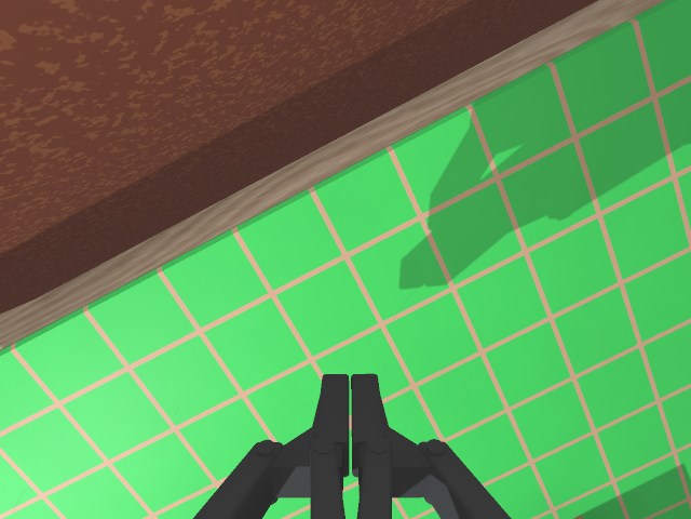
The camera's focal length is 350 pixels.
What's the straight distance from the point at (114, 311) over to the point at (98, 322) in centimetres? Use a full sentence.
The straight-line distance between the point at (114, 311) and the point at (98, 322) is 0.9 centimeters.
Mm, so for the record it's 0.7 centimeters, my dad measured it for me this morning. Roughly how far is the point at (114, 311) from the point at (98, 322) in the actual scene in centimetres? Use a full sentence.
The straight-line distance between the point at (114, 311) and the point at (98, 322) is 0.7 centimeters.
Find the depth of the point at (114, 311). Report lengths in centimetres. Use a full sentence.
The point at (114, 311) is at a depth of 12.1 centimeters.
